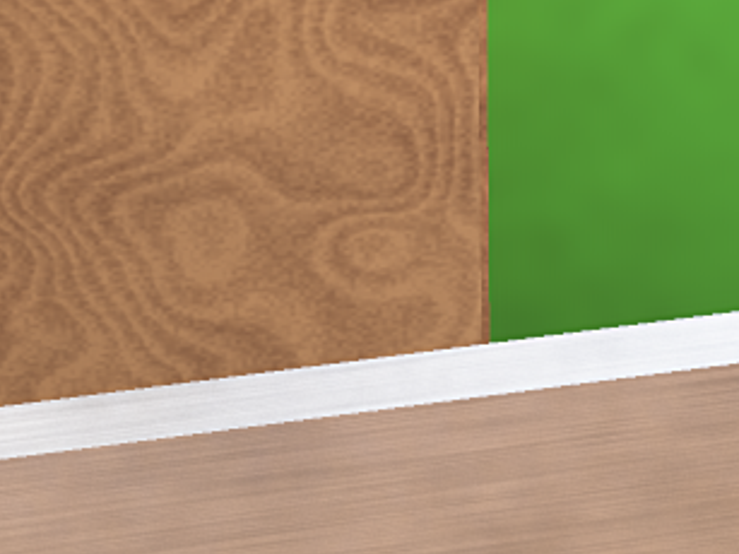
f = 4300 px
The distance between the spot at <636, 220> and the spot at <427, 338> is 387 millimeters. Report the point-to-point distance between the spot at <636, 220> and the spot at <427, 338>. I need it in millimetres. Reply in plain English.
I get 387 millimeters.
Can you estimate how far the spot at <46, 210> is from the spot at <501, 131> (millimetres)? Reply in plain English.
429 millimeters
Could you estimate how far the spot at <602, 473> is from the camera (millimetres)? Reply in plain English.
1238 millimeters.
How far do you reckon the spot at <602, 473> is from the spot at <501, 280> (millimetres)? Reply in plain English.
I get 705 millimeters.
